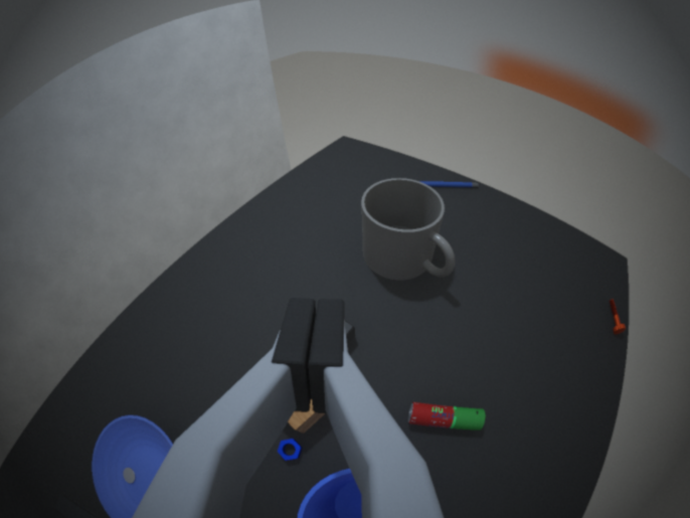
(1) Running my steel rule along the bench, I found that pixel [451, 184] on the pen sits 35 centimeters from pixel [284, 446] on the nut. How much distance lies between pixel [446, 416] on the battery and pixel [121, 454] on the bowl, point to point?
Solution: 28 centimeters
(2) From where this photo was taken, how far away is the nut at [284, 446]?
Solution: 17.8 centimeters
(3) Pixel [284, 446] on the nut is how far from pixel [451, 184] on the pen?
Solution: 35 centimeters
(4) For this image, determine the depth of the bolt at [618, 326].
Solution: 19.6 centimeters
